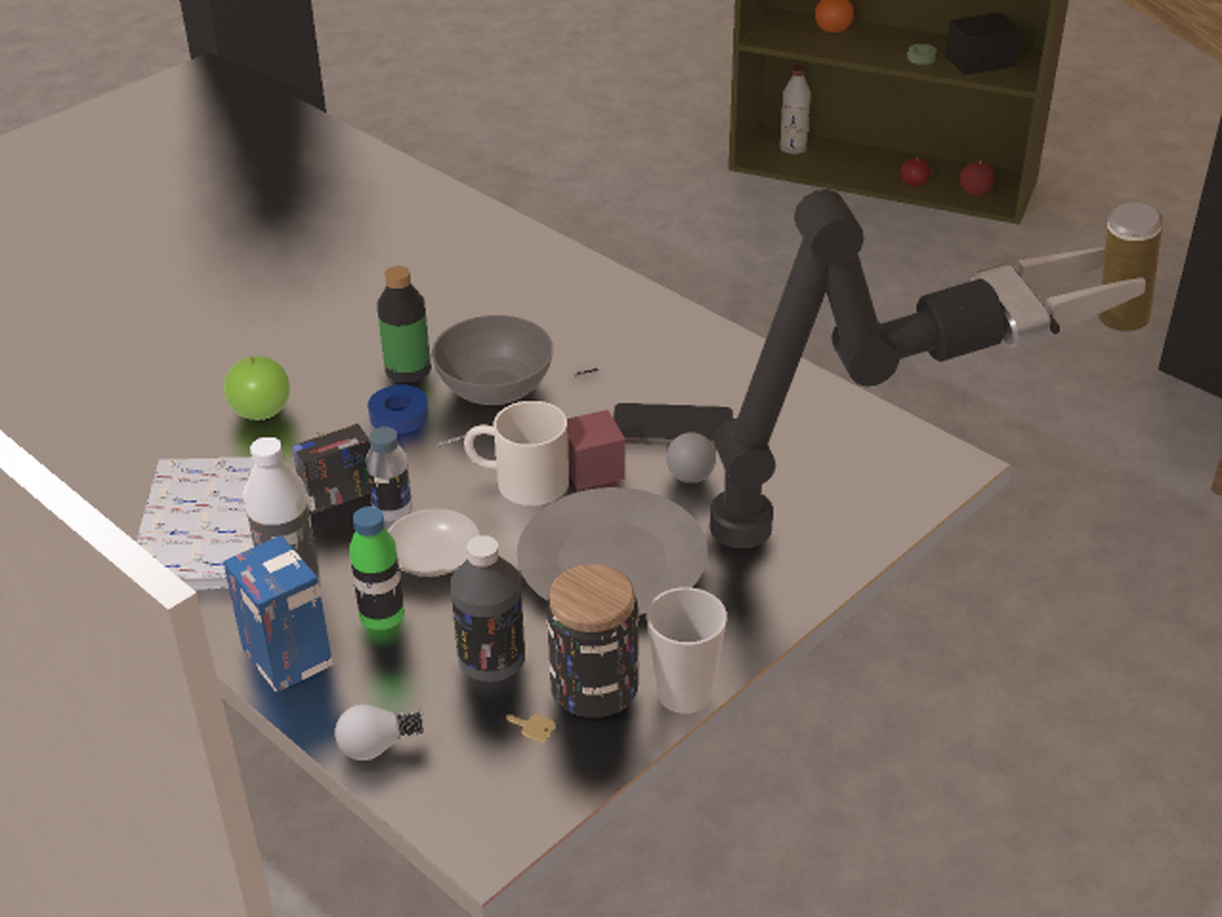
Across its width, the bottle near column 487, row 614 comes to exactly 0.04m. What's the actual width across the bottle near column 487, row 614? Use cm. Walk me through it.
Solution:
Actual span = 4.0 cm (given)
So the width is 4.0 cm.
